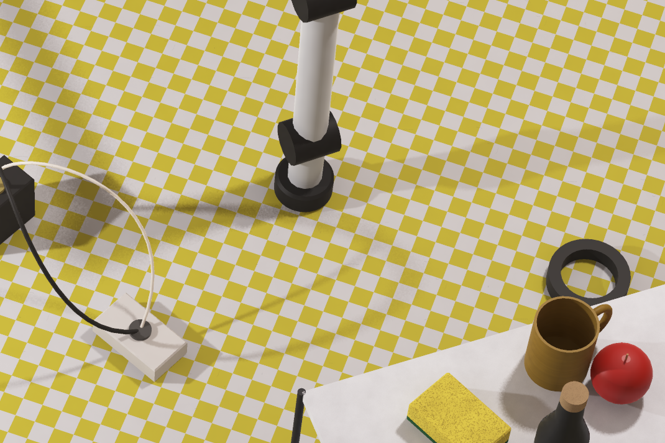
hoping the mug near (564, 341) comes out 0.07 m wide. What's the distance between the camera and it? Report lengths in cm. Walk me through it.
Real size ~ 7.6 cm
Edge pixels: (532, 327), (592, 353)
Size in the image = sqrt((592 - 532)**2 + (353 - 327)**2) = 65 px
Focal length ~ 2960 px
Depth = focal length * real size / size in the image = 2960 * 7.6 / 65 = 346.1 cm
